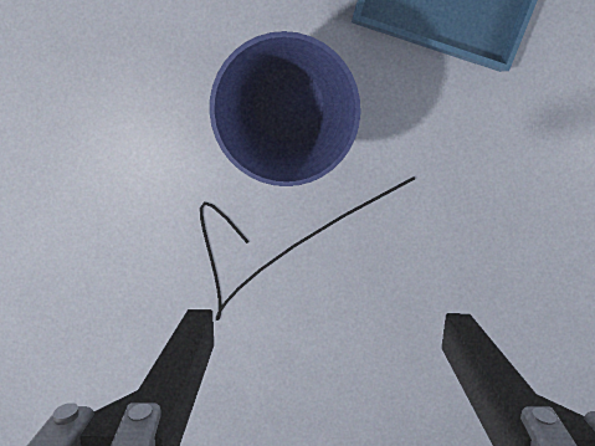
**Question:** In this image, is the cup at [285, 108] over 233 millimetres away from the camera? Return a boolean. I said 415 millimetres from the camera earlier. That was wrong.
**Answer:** True

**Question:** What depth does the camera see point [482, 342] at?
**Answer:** 121 millimetres

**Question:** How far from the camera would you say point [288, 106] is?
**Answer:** 357 millimetres

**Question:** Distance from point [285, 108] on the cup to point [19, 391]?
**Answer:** 383 millimetres

